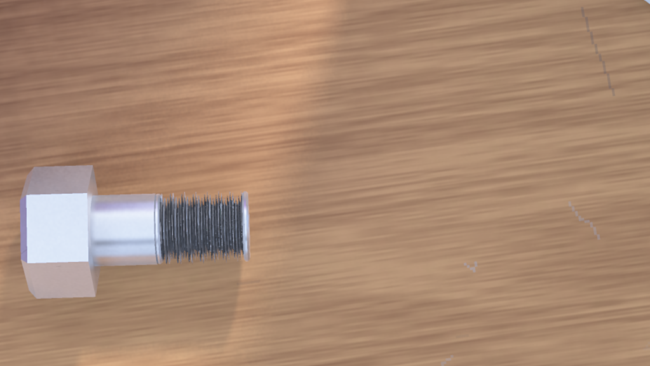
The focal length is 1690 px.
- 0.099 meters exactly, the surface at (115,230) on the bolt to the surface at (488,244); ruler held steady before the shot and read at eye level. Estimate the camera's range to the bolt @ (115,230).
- 0.42 meters.
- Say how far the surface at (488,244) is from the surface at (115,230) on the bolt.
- 0.099 meters.
